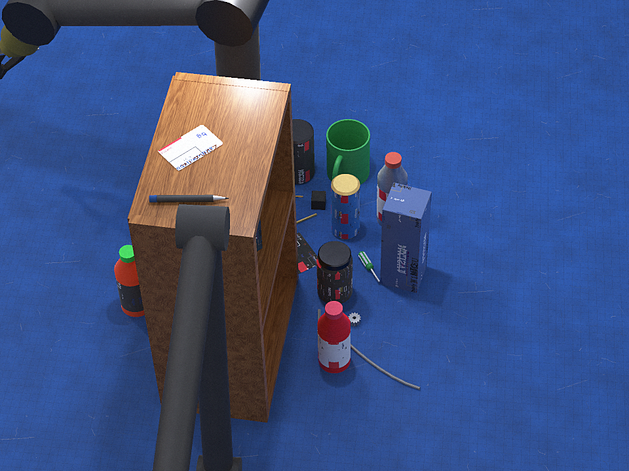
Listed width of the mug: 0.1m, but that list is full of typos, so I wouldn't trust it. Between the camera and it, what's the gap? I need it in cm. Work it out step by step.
True size ≈ 8.1 cm
Edges: (326, 152), (369, 152)
Apparent size = 369 − 326 = 43 px
Focal length ≈ 1470 px
Depth = focal length × true size ÷ apparent size = 1470 × 8.1 ÷ 43 = 276.9 cm
